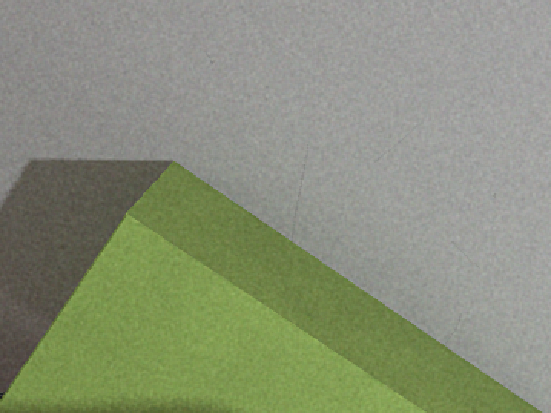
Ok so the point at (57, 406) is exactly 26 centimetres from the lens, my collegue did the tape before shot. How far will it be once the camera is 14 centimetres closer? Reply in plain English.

It works out to 12 centimetres.

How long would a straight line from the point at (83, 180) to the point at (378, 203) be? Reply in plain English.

Measured in 3D, the distance from the point at (83, 180) to the point at (378, 203) is 10.4 centimetres.

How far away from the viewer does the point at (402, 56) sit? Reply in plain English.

The depth of the point at (402, 56) is 29.9 centimetres.

